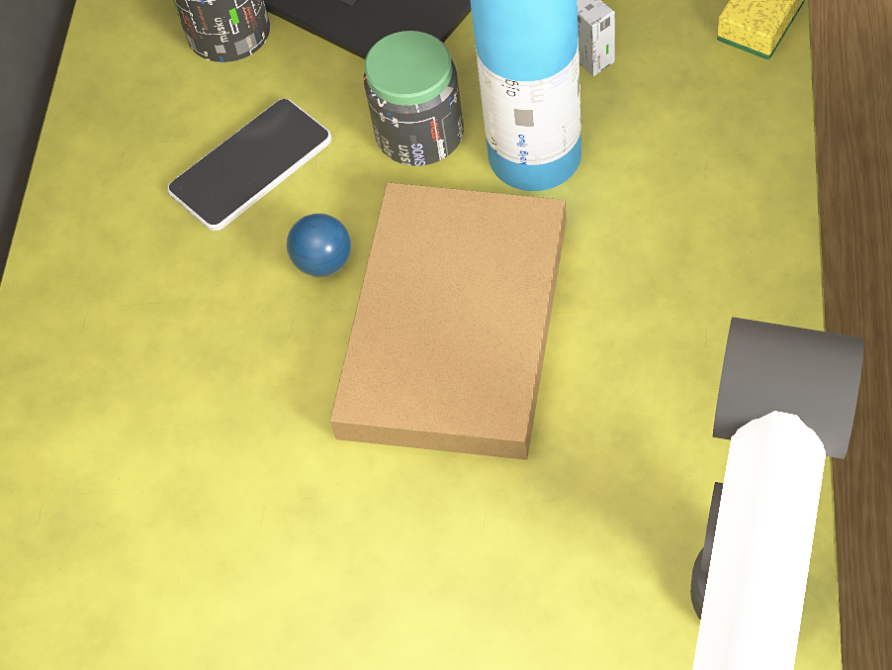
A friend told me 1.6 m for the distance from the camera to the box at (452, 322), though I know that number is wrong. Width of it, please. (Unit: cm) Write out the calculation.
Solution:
Depth: about 133.2 cm
Edges: (357, 304), (547, 335)
Size in the image = sqrt((547 - 357)^2 + (335 - 304)^2) = 193 px
Focal length: about 1560 px
True size = depth * size in the image / focal length = 133.2 * 193 / 1560 = 16.5 cm
